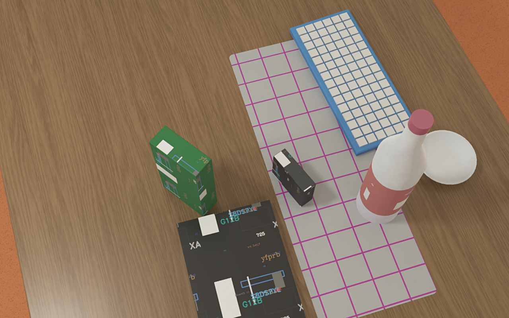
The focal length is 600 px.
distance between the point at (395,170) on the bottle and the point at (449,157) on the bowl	10.8 inches
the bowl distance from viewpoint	43 inches
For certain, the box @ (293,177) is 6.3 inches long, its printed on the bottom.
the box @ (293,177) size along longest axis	6.3 inches
